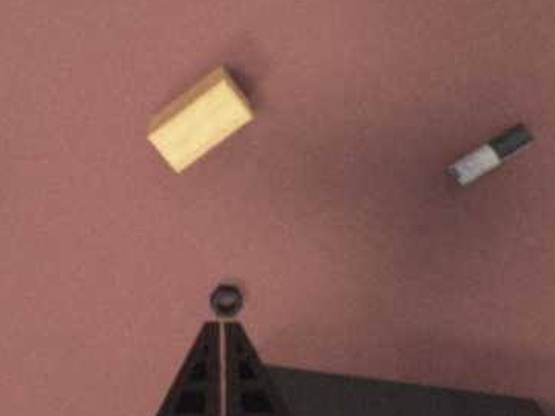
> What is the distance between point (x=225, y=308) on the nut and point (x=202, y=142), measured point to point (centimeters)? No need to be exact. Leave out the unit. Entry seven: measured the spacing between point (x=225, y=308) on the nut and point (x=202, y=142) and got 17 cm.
17
